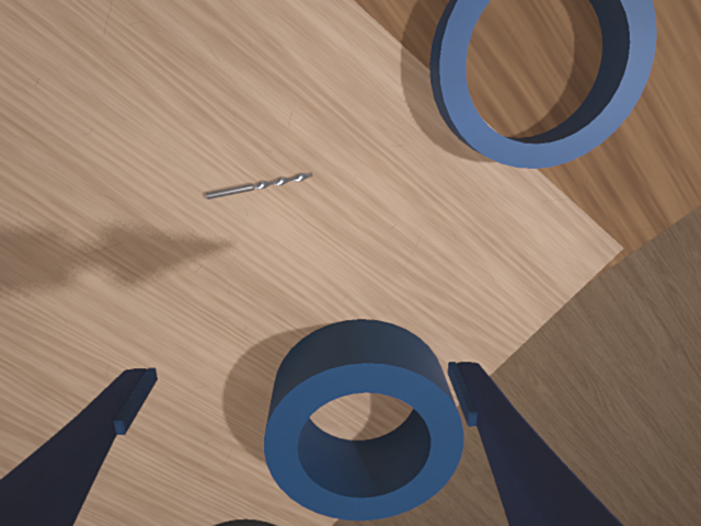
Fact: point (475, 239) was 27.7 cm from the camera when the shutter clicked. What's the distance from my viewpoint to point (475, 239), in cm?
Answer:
27.7 cm
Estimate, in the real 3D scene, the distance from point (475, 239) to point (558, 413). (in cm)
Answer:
around 138.7 cm
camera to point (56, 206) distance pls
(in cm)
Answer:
around 26 cm
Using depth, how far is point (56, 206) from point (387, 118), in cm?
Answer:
around 18.6 cm
